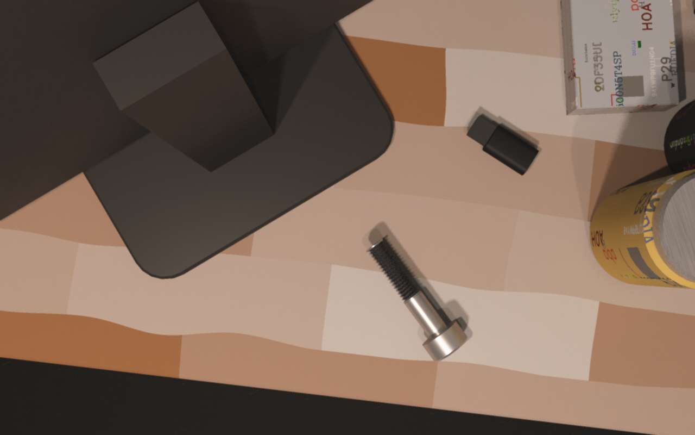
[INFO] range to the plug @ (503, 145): 67 centimetres
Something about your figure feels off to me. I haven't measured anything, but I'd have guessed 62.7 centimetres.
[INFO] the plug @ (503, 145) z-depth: 67 centimetres
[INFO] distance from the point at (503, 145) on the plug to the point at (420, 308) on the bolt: 13.5 centimetres
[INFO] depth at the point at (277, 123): 67.5 centimetres
